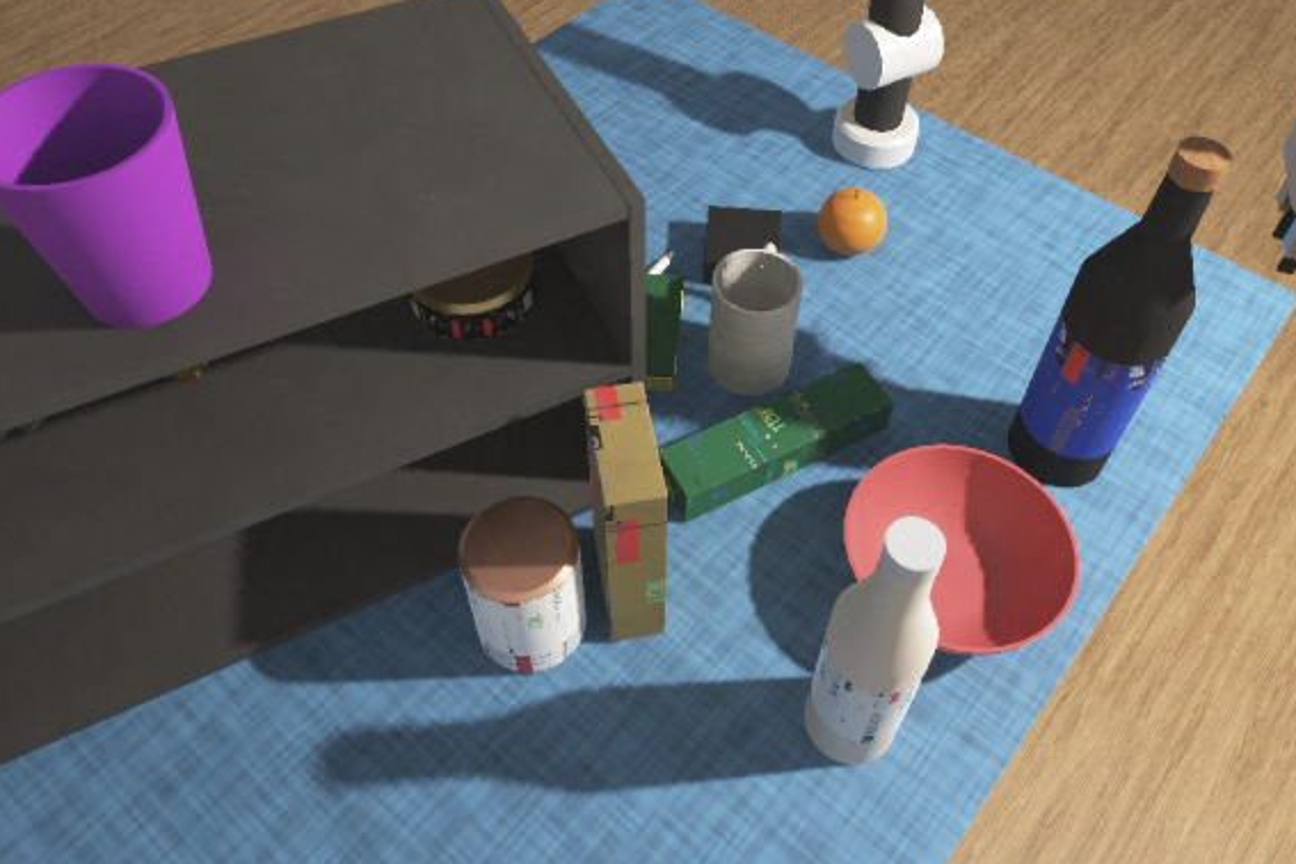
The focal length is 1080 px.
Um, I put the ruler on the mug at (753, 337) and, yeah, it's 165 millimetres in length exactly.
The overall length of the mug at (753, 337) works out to 165 millimetres.
